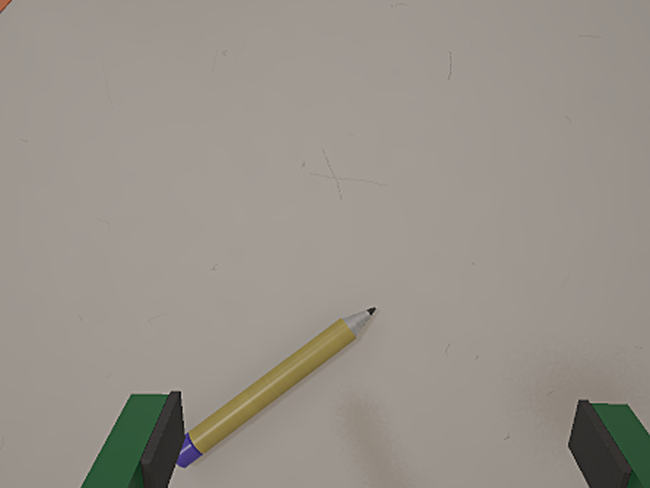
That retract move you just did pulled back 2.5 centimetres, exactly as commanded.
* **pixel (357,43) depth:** 24.6 centimetres
